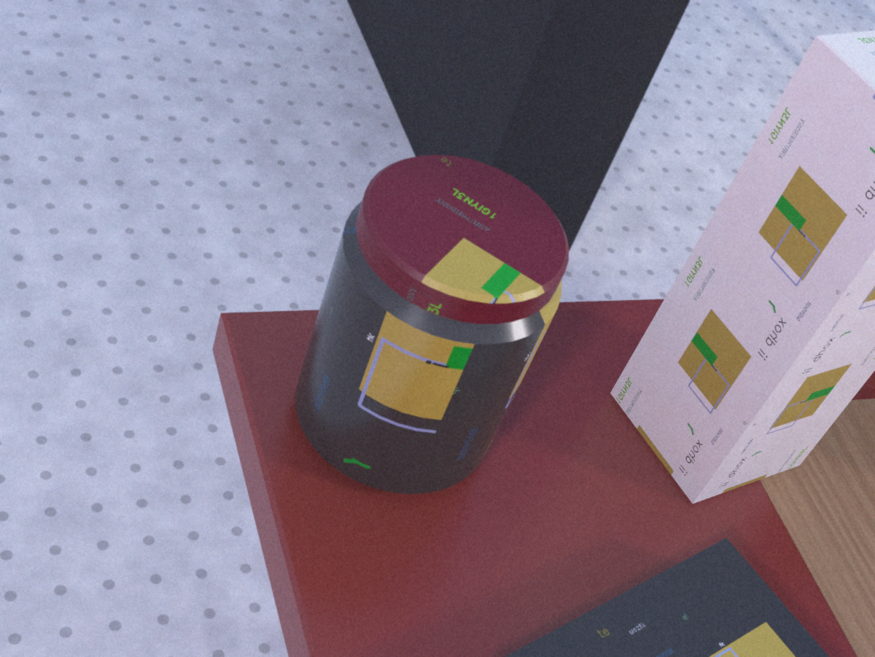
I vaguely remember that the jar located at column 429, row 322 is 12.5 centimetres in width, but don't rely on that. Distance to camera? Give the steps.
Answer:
Actual size ≈ 8.6 cm
Opposite edges: (324, 293), (533, 357)
Size in pixels = √((533 − 324)² + (357 − 293)²) = 219 px
Focal length ≈ 1230 px
Depth = focal length × actual size / size in pixels = 1230 × 8.6 / 219 = 48.3 cm
